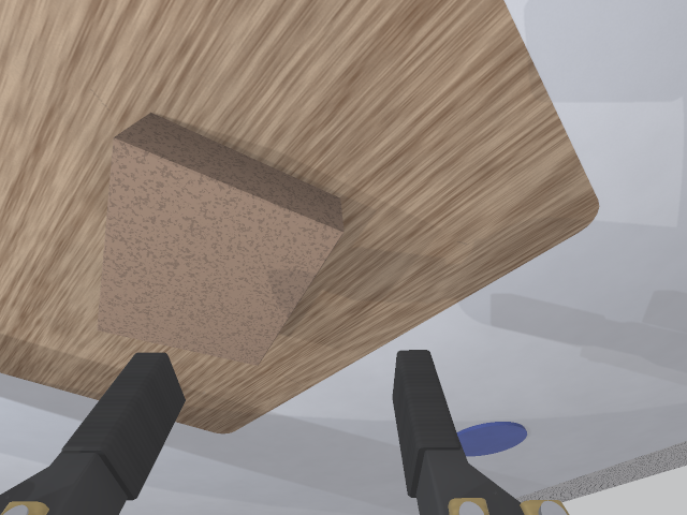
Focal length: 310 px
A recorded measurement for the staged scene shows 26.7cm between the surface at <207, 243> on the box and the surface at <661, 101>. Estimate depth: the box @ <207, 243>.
about 17cm

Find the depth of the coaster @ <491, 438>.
about 47.6cm

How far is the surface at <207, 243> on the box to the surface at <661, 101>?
26.7cm

